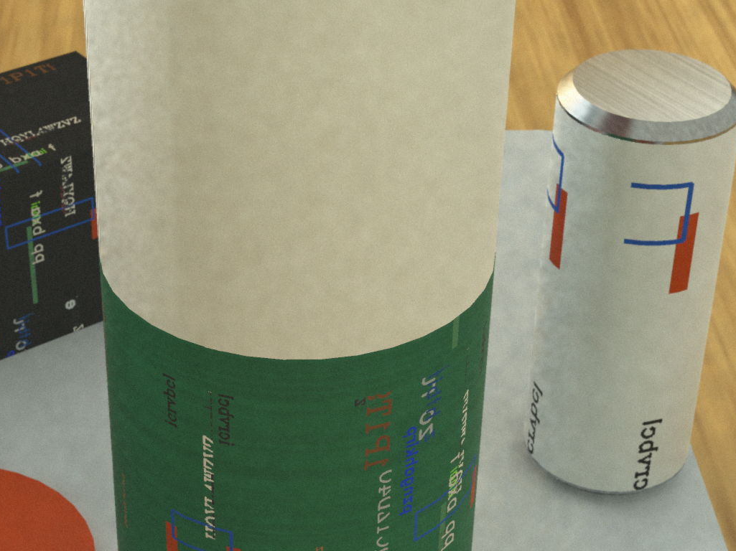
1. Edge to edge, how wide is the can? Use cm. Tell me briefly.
About 5.2 centimeters across.
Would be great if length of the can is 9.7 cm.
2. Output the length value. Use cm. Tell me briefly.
Around 13.9 centimeters long.
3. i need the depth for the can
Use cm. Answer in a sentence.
It's about 51.9 centimeters away.
